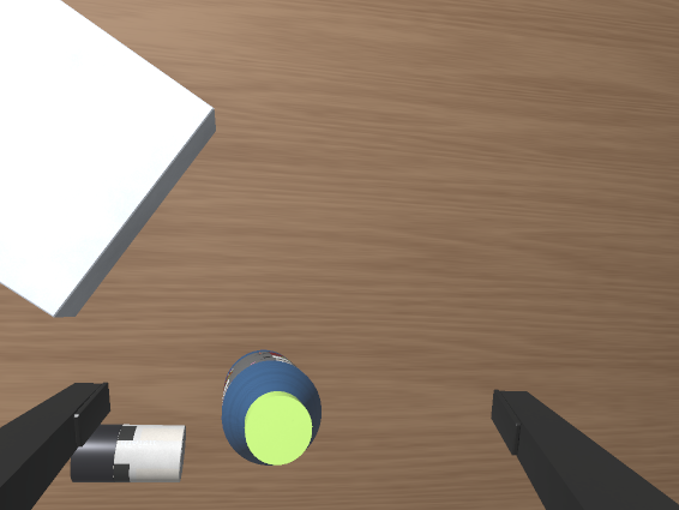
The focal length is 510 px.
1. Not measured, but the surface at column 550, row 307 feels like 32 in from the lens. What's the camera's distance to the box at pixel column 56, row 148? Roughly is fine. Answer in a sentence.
That's 12 in.
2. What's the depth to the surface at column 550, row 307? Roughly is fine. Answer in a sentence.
Its depth is about 16 in.
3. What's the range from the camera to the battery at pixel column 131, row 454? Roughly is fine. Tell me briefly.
About 12 in from the camera.
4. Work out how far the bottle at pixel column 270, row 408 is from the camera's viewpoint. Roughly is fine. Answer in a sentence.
It's about 9 in away.
